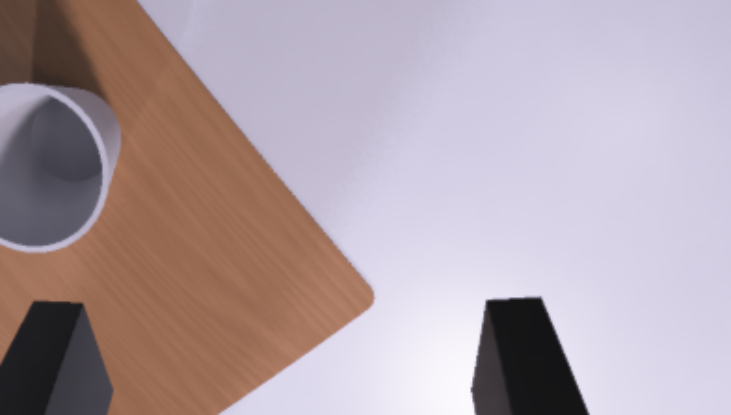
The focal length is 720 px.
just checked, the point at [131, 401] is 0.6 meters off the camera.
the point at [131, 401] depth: 0.6 meters
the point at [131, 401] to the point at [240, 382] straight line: 0.1 meters
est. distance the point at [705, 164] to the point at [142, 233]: 0.5 meters
